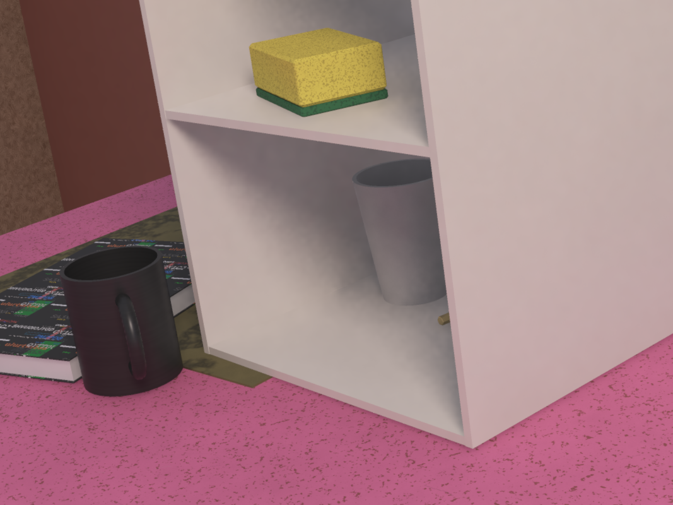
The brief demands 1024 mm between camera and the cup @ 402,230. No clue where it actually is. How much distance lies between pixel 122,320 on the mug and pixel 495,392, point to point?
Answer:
253 mm
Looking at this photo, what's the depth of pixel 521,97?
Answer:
775 mm
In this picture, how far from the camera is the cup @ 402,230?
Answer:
981 mm
